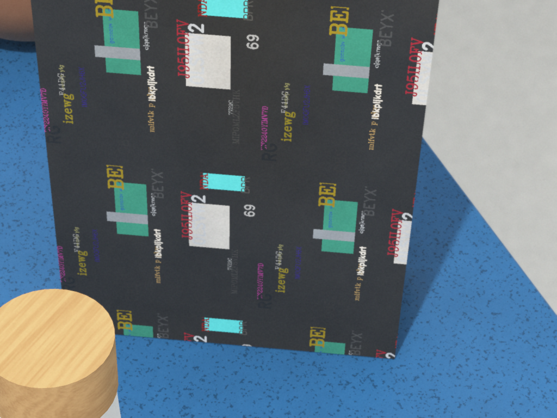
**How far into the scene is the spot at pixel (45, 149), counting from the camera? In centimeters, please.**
73 cm

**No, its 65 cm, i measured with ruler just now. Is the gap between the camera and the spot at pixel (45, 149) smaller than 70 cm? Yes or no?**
yes

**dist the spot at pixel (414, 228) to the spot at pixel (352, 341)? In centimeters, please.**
8 cm

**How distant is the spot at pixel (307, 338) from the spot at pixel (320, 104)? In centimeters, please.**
11 cm

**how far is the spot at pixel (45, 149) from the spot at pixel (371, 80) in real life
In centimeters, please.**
22 cm

